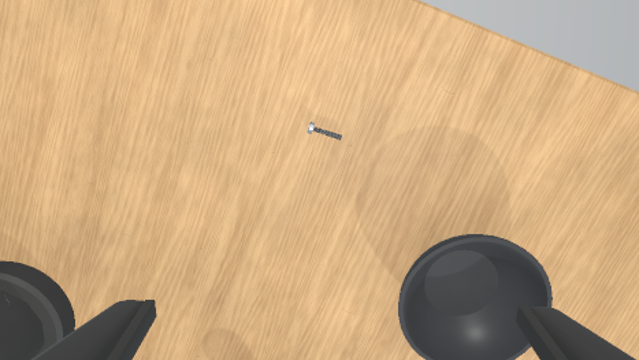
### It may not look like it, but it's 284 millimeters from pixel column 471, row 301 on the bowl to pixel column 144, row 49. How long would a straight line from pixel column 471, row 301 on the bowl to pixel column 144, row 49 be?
284 millimeters

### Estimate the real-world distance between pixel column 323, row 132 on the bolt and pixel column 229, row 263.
I get 119 millimeters.

